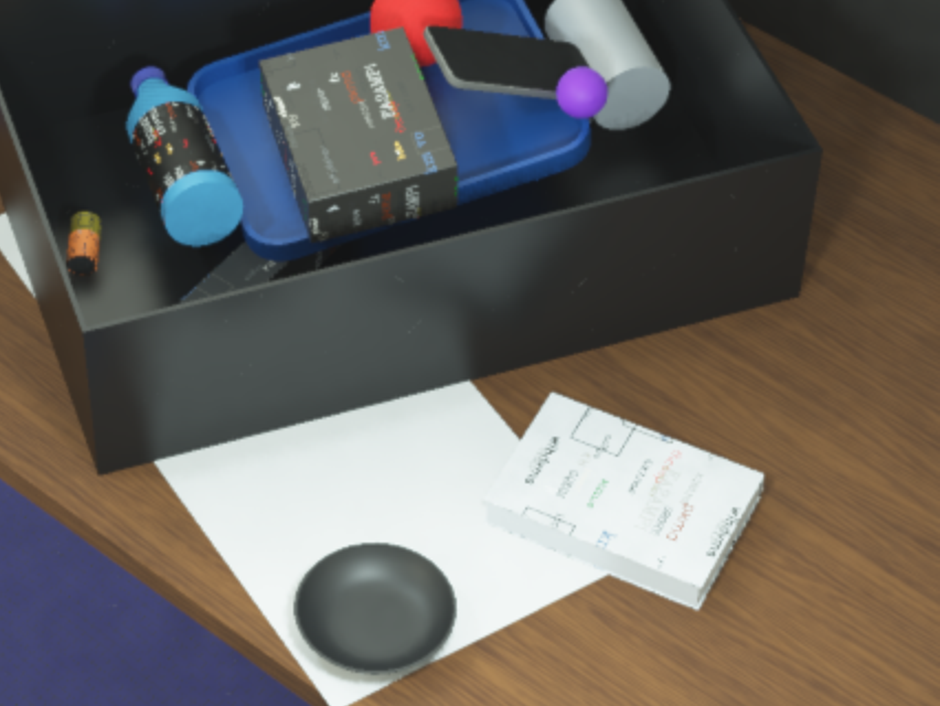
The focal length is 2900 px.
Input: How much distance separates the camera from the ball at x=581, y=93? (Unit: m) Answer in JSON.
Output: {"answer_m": 2.37}
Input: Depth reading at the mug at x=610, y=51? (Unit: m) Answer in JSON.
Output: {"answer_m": 2.46}
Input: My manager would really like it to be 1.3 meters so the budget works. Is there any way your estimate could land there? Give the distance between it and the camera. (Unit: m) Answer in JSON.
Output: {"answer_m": 2.46}
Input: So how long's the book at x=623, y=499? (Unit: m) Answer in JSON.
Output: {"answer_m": 0.18}
